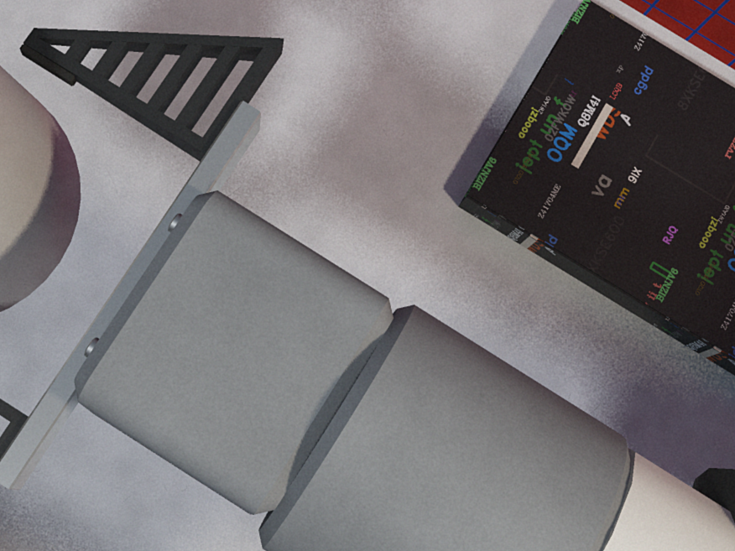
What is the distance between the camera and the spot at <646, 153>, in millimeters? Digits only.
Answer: 669
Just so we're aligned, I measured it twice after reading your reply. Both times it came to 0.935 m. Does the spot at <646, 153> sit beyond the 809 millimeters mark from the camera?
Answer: yes
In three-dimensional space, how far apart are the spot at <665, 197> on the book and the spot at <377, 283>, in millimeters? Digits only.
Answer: 203
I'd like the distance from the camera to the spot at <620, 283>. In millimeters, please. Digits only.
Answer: 913
